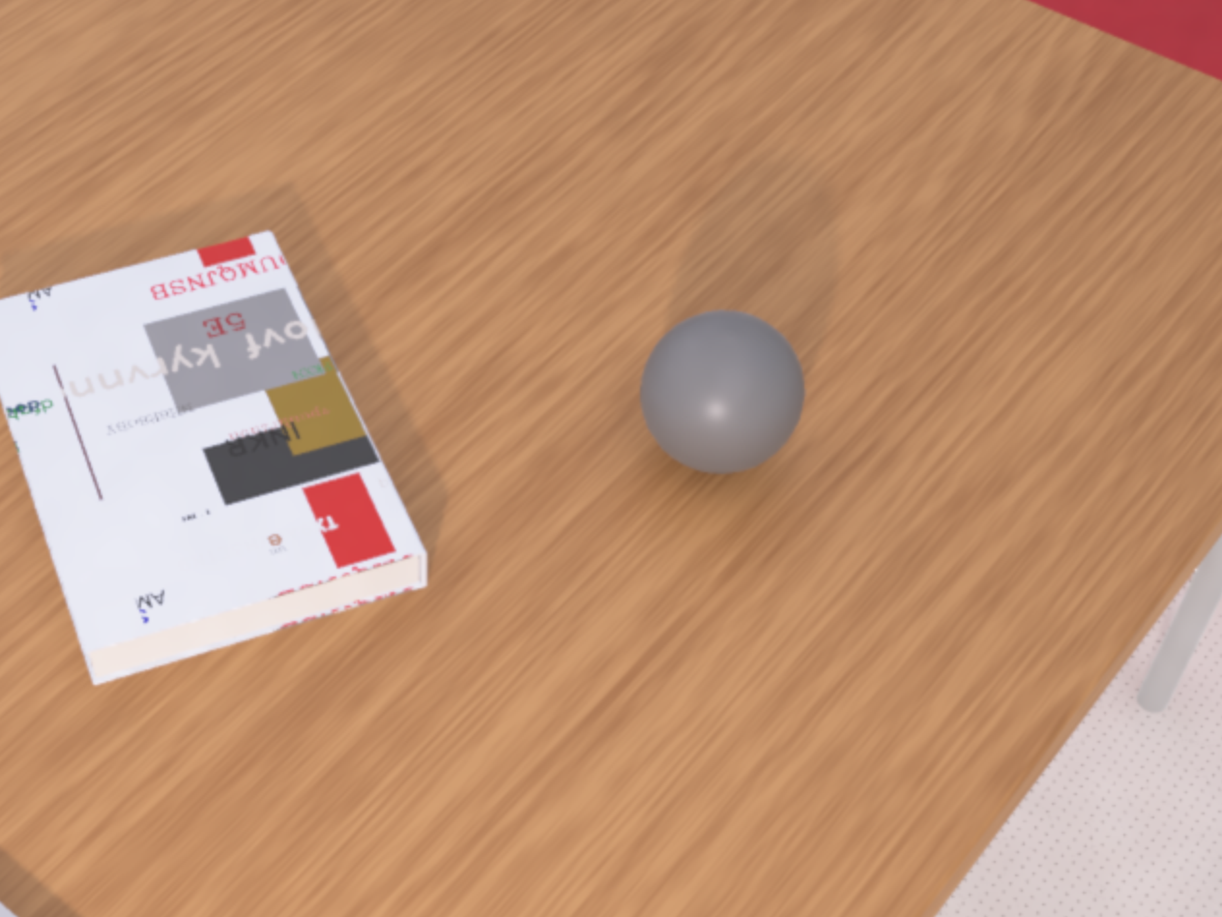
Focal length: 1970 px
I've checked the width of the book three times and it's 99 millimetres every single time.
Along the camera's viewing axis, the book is 577 millimetres out.
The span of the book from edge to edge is 99 millimetres.
